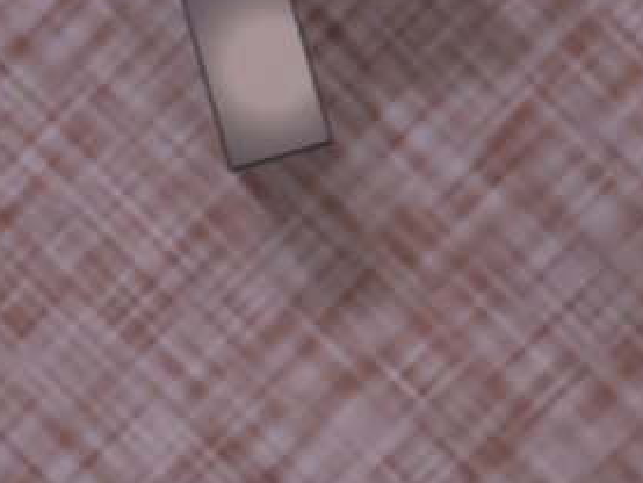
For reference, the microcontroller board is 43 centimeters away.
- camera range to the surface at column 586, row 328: 19.2 centimeters
